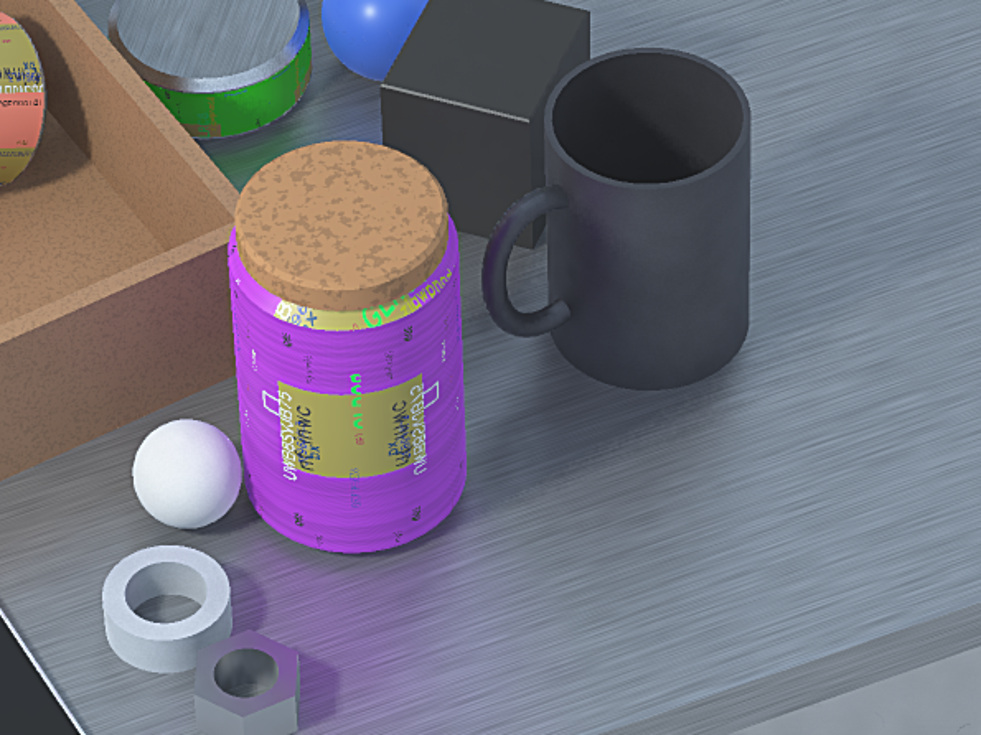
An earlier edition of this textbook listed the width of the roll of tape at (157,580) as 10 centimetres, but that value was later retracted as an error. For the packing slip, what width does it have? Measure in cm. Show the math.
Distance from the camera ≈ 236.5 cm
Edge pixels: (104, 608), (229, 608)
Apparent span = 229 − 104 = 125 px
Focal length ≈ 6150 px
Actual span = distance from the camera × apparent span / focal length = 236.5 × 125 / 6150 = 4.8 cm
